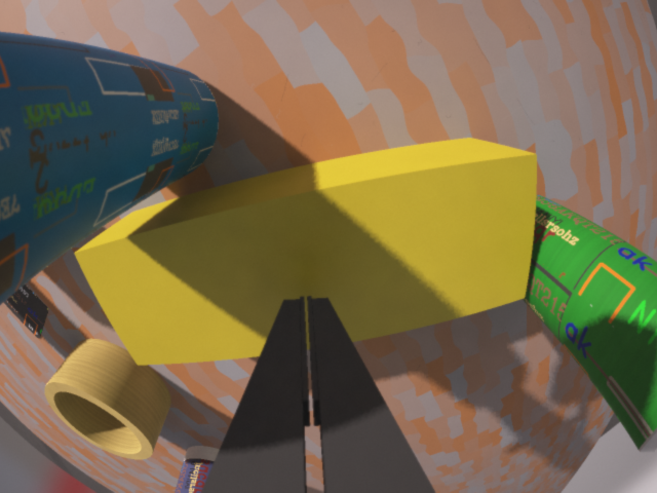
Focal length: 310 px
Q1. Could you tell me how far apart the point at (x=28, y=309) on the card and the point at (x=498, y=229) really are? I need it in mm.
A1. approx. 315 mm

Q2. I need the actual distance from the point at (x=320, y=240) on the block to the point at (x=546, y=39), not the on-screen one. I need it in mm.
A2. approx. 165 mm

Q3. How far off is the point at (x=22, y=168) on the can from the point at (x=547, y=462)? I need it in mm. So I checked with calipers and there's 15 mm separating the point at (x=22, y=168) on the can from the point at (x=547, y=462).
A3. That 15 mm doesn't fit this picture. I'd estimate 675 mm.

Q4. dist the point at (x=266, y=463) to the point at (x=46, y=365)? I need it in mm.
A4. approx. 302 mm

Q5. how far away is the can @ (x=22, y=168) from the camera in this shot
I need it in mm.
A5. approx. 25 mm

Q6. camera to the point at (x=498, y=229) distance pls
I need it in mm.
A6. approx. 97 mm

